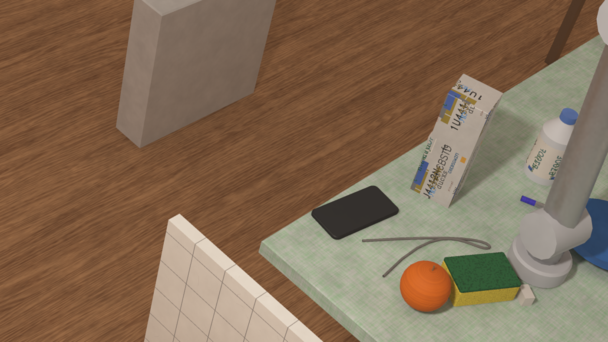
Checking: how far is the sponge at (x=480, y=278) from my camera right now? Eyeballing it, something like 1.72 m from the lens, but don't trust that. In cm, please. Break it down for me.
True span ≈ 8.0 cm
Endpoints: (478, 254), (484, 303)
Span in the image = sqrt((484 - 478)^2 + (303 - 254)^2) = 49 px
Focal length ≈ 1140 px
Distance = focal length * true span / span in the image = 1140 * 8.0 / 49 = 186.1 cm
